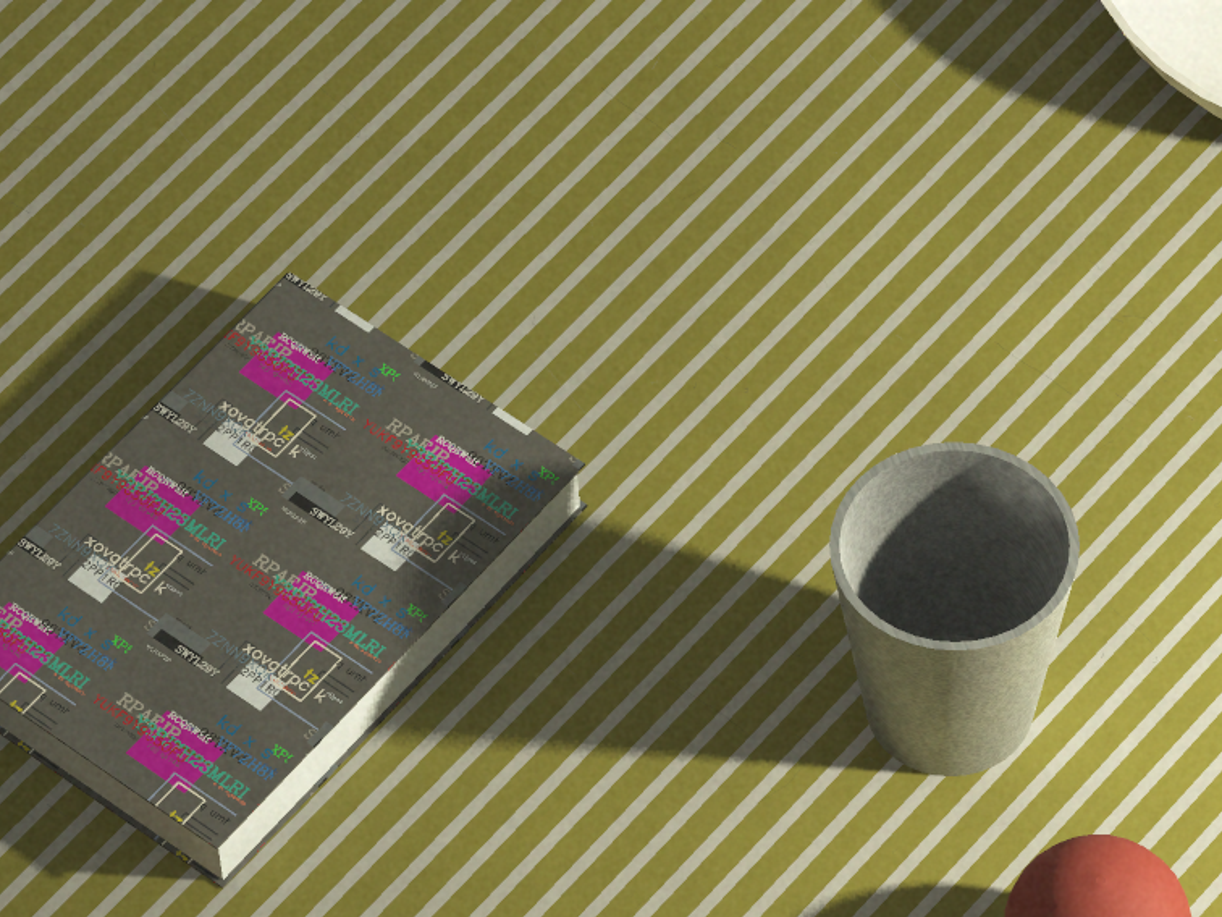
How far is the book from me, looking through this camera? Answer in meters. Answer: 2.16 m
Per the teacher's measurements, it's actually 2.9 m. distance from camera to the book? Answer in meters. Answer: 2.9 m
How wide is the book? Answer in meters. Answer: 0.17 m
